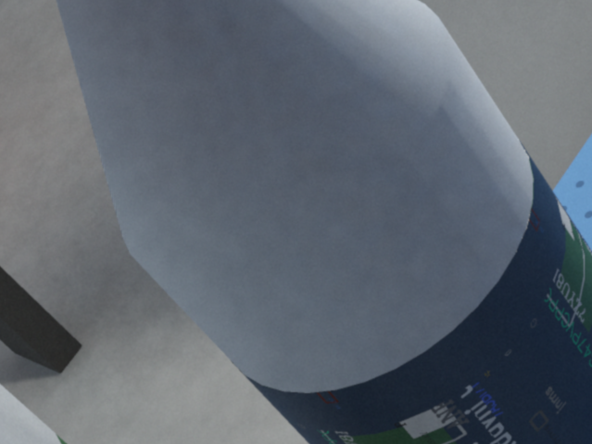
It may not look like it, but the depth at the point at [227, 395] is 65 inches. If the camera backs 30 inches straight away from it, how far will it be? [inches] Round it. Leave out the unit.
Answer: 95
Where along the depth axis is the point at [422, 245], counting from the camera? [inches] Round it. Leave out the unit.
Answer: 9
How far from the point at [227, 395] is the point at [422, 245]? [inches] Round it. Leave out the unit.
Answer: 57
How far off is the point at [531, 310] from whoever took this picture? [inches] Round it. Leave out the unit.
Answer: 9
